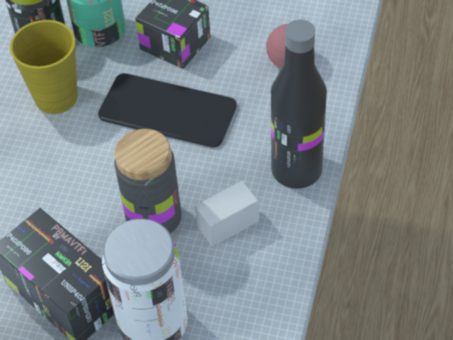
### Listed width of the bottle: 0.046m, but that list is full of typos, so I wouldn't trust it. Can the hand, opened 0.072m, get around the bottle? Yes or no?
Yes.

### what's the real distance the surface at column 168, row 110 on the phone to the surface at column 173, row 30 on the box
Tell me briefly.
approx 0.099m

